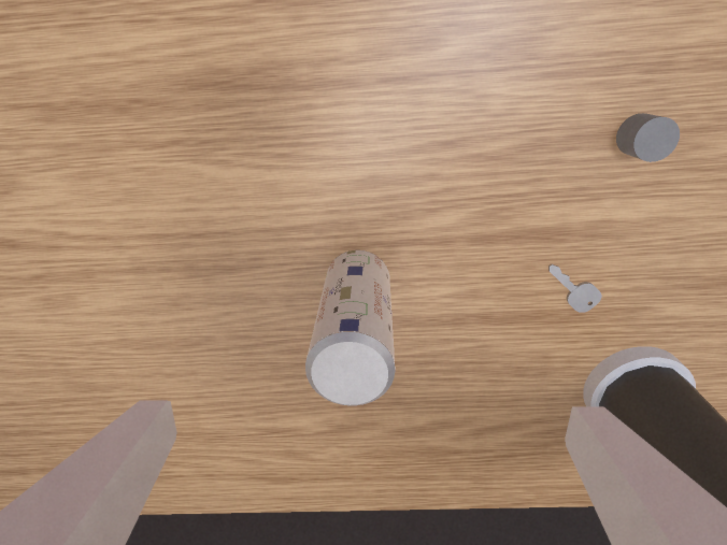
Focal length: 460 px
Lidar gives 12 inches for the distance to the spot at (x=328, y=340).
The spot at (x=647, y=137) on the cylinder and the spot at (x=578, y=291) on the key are 6 inches apart.
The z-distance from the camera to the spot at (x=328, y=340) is 12 inches.
